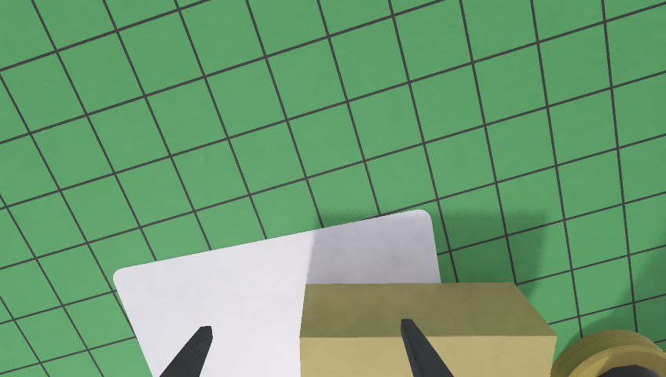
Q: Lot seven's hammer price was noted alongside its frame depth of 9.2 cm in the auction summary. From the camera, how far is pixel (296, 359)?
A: Somewhere near 31.2 cm.
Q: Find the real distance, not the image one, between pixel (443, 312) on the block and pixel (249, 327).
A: Just about 14.2 cm.
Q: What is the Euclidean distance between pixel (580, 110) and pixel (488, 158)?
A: Looks like 6.3 cm.
